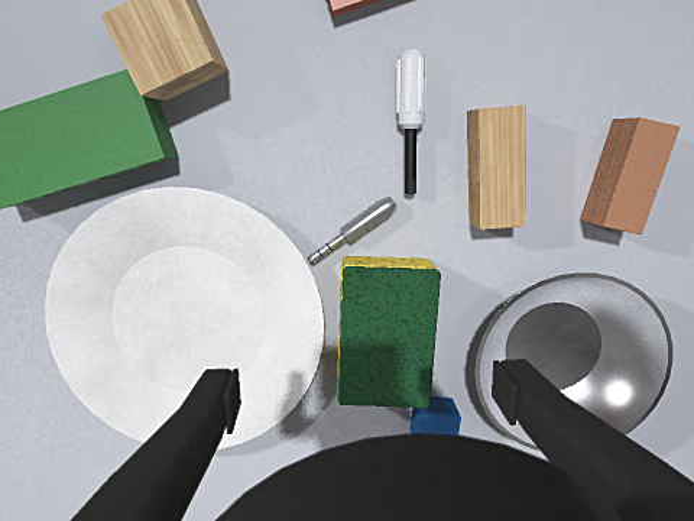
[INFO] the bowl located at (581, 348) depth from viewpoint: 15 in
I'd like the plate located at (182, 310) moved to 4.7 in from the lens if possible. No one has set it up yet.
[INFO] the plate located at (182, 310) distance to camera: 14.4 in
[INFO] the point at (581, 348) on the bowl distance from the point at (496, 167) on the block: 6 in
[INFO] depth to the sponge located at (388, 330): 13.3 in
